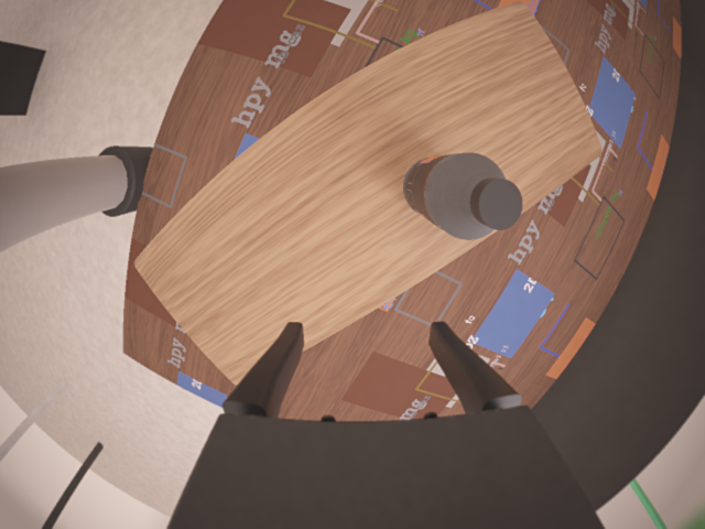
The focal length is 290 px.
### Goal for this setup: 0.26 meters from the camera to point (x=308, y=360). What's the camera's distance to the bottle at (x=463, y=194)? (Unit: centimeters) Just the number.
16.8

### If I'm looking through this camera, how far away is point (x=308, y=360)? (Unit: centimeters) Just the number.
35.6

